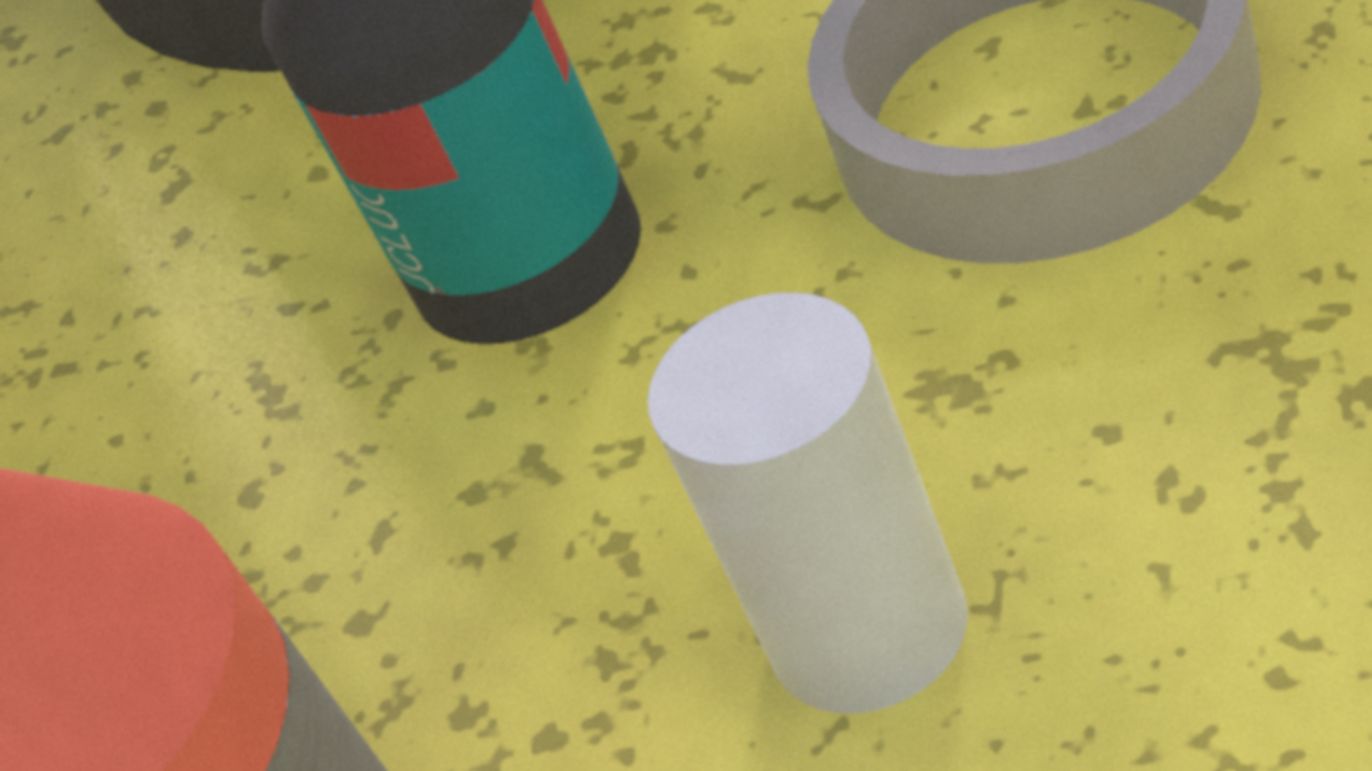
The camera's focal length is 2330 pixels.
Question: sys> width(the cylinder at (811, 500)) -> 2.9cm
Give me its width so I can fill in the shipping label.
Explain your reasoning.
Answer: Physical size ≈ 2.9 cm (as stated)
Answer: 2.9 cm
